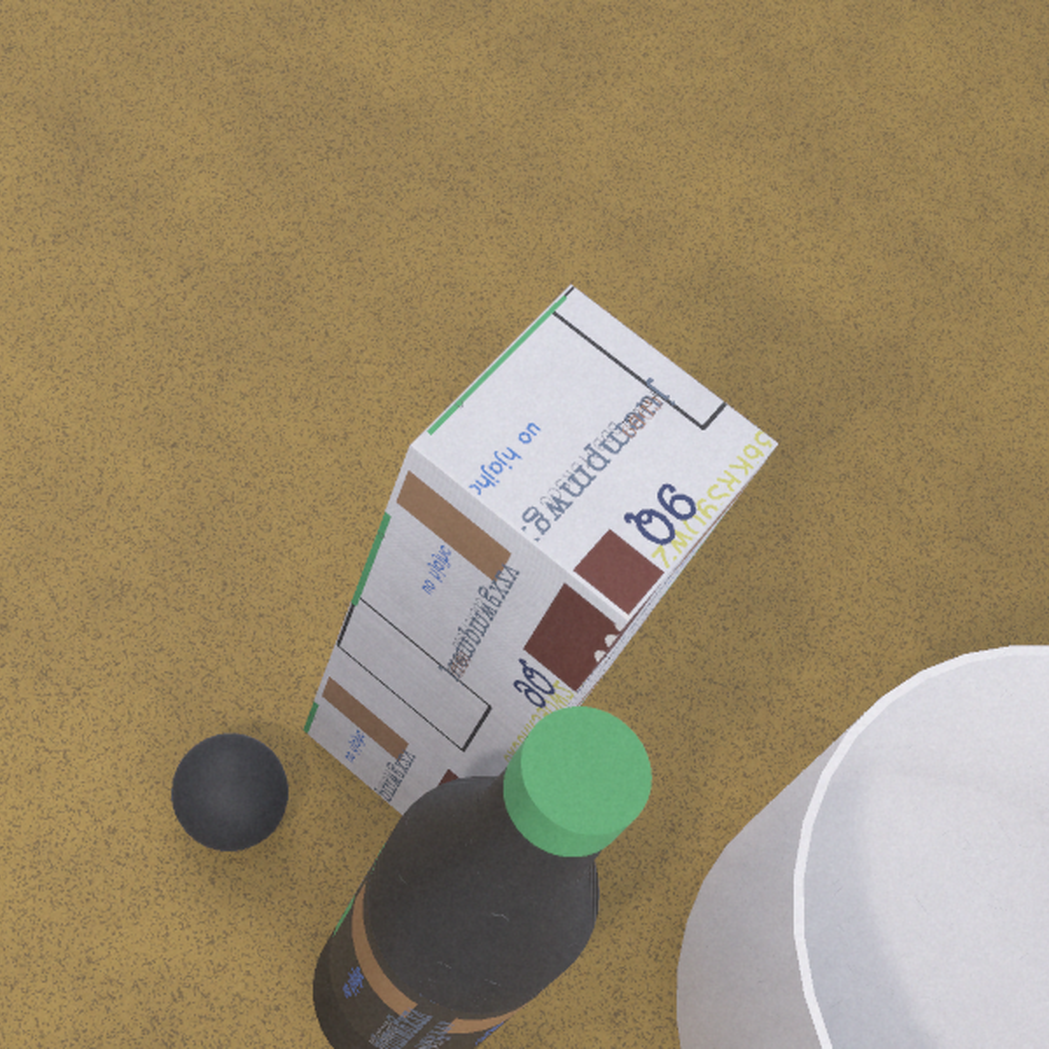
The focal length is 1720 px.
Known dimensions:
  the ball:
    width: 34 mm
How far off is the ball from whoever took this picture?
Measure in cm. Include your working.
Real span = 3.4 cm (as stated)
Edges: (172, 791), (287, 791)
Span in the image = 287 − 172 = 115 px
Distance from the camera = focal length × real span / span in the image = 1720 × 3.4 / 115 = 50.9 cm
